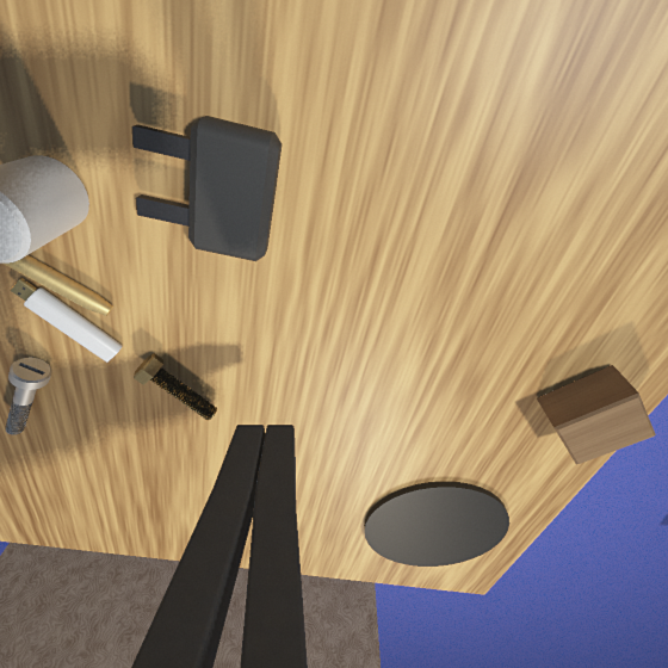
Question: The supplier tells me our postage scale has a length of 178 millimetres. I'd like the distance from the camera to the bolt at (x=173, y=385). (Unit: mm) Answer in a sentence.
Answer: The range from the camera to the bolt at (x=173, y=385) is 181 millimetres.

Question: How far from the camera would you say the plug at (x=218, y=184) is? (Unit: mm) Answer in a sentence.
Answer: The distance from the camera to the plug at (x=218, y=184) is 126 millimetres.

